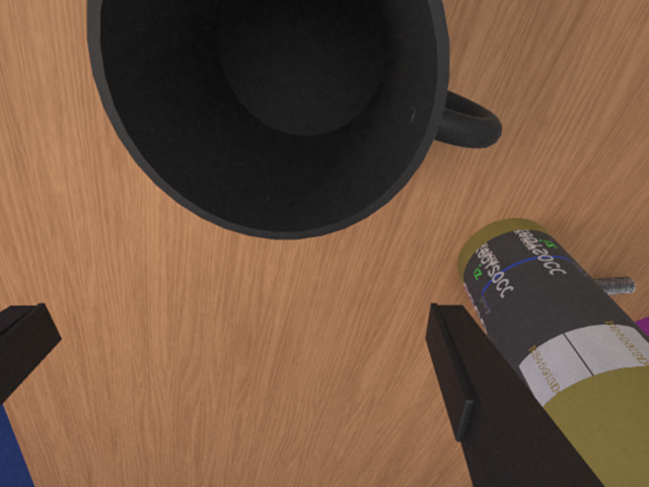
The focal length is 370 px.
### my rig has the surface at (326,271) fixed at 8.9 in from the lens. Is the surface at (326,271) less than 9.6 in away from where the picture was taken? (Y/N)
Y

